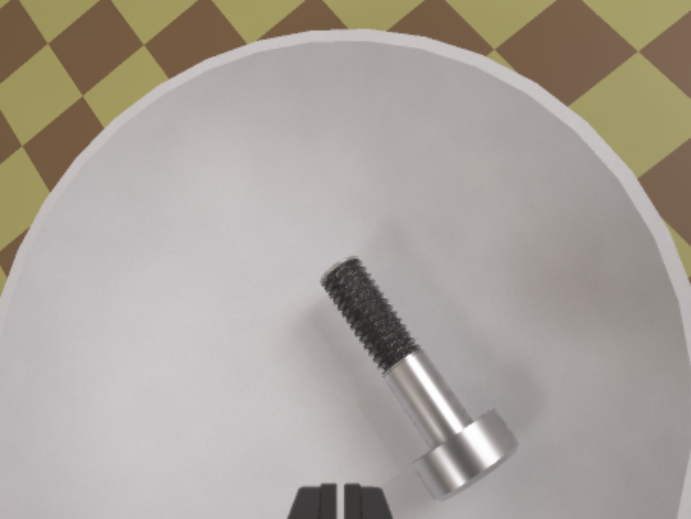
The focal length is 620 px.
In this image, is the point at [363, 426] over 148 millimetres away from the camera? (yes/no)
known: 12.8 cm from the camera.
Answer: No.
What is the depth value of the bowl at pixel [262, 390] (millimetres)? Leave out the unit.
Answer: 134
